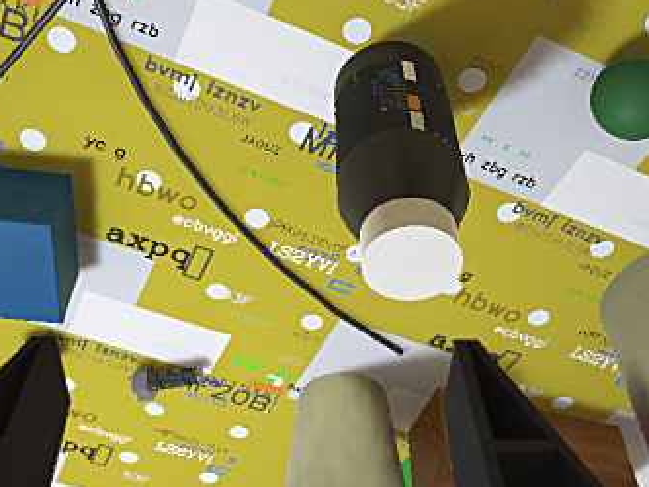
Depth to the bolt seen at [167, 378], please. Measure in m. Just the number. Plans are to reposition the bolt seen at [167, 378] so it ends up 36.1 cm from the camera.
0.413
